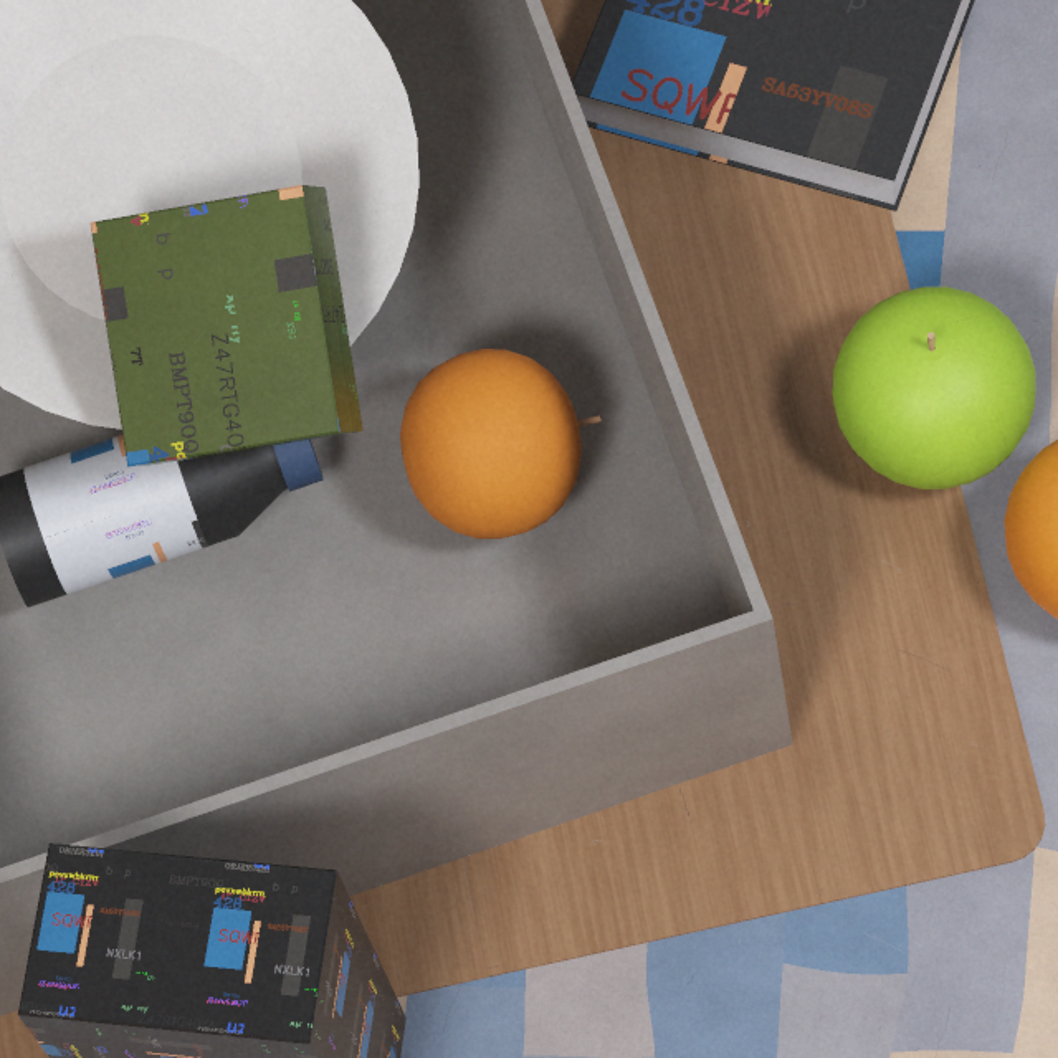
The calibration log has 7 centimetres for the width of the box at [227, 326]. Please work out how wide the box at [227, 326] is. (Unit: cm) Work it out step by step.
Actual size ~ 7.0 cm (from the question)
There's nothing to calculate: the width is 7.0 cm.
